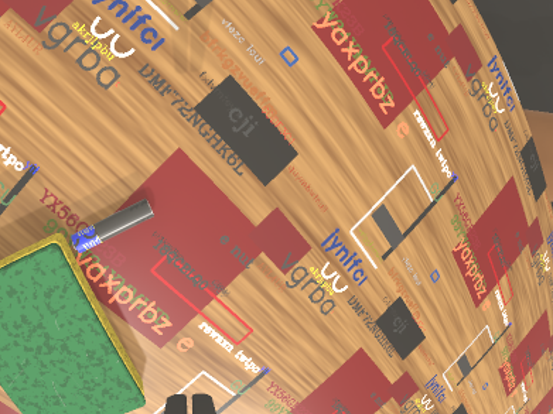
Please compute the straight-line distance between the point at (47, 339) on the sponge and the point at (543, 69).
about 63.7cm
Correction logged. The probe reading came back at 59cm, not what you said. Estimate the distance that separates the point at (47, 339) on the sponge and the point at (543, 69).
59cm
